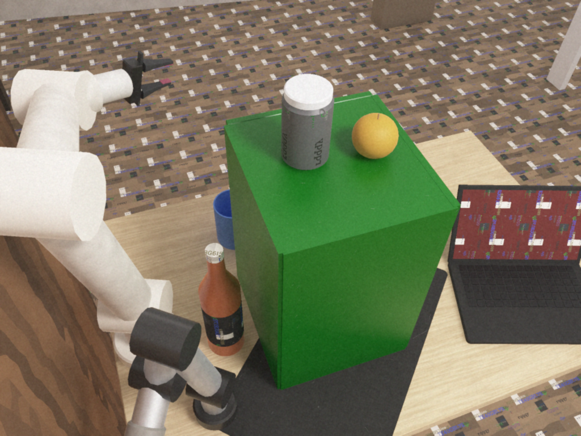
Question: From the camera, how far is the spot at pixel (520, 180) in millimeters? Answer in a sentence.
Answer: The camera is separated from the spot at pixel (520, 180) by 2803 mm.

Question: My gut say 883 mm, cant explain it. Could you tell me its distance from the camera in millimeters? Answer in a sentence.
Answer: The spot at pixel (520, 180) has a depth from the camera of 2803 mm.

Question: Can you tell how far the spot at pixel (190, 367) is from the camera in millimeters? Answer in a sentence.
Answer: The spot at pixel (190, 367) is at a depth of 735 mm.

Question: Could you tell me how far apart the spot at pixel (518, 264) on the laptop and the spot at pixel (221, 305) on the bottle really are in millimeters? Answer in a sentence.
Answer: The vector from the spot at pixel (518, 264) on the laptop to the spot at pixel (221, 305) on the bottle has a length of 714 mm.

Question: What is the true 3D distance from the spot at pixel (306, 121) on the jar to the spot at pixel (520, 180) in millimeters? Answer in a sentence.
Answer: From the spot at pixel (306, 121) on the jar to the spot at pixel (520, 180) it is 2358 mm.

